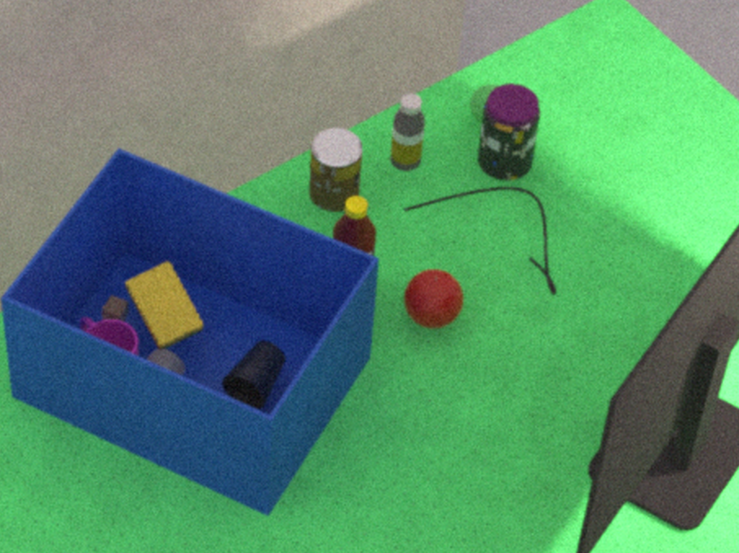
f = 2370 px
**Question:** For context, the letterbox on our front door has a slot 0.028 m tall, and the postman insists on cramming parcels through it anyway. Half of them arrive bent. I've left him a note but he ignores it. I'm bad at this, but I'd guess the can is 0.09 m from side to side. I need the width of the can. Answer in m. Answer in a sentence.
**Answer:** The width across the can works out to 0.07 m.

